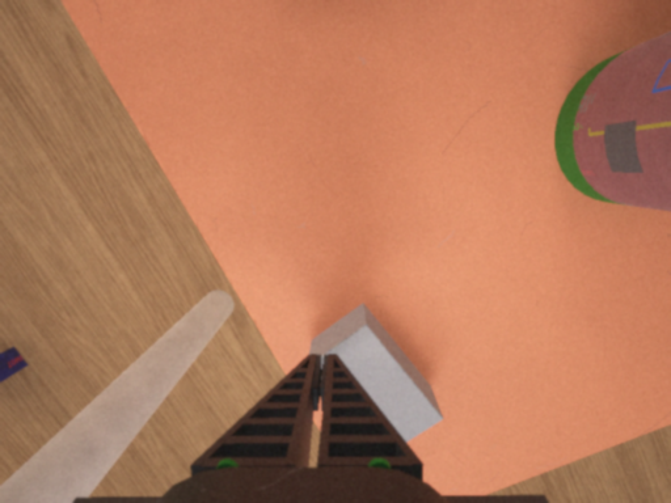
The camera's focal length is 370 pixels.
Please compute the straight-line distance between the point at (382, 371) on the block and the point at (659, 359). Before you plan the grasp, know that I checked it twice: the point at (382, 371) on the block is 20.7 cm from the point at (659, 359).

20.7 cm

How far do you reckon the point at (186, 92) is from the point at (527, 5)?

21.2 cm

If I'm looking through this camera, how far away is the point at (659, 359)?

26.3 cm

